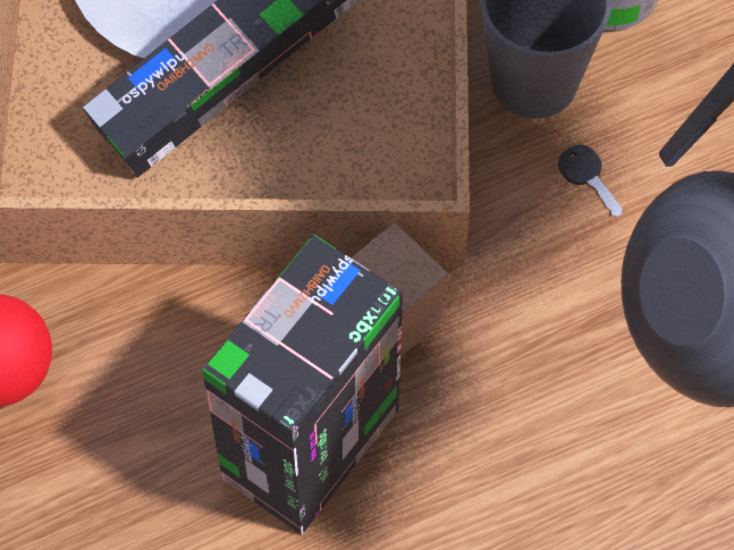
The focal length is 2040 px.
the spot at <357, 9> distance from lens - 134.5 centimetres
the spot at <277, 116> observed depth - 131 centimetres
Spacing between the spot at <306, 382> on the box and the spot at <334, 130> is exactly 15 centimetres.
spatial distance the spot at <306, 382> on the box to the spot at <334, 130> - 15 centimetres
